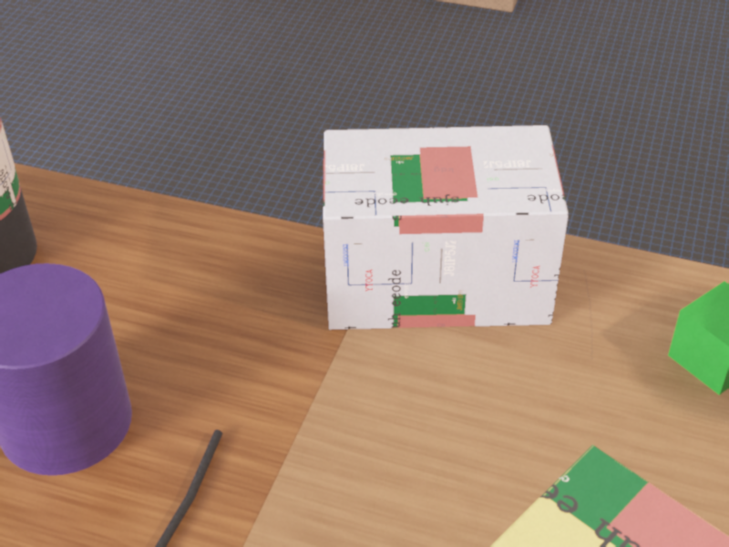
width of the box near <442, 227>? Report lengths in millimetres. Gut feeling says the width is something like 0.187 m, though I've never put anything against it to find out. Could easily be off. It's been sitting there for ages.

Probably around 111 millimeters.

